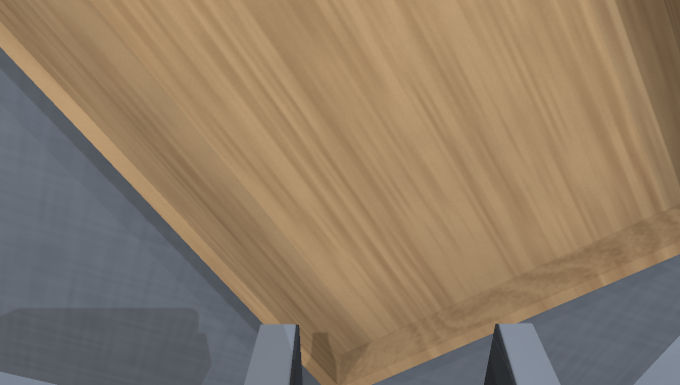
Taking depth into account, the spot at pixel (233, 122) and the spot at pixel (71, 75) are 5.5 cm apart.
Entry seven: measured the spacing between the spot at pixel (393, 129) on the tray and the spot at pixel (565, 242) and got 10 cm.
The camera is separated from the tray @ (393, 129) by 23.6 cm.
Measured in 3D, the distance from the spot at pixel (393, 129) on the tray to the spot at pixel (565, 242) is 10 cm.
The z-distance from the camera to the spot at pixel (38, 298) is 29 cm.
